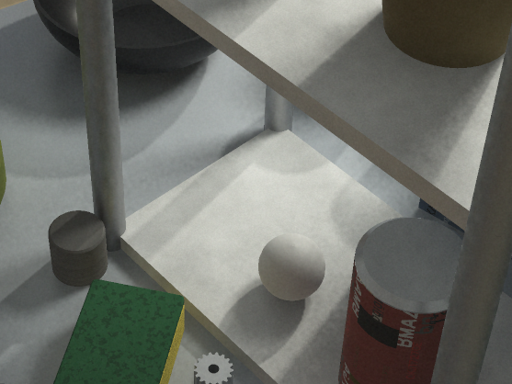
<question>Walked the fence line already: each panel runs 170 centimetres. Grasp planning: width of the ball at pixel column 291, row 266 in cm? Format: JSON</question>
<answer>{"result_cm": 4}</answer>
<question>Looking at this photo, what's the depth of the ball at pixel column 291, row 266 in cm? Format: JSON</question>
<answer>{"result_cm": 75}</answer>
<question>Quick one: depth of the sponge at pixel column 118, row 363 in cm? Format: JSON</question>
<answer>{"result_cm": 72}</answer>
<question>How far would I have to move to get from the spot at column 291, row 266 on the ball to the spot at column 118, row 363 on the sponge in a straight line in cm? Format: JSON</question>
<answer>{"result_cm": 12}</answer>
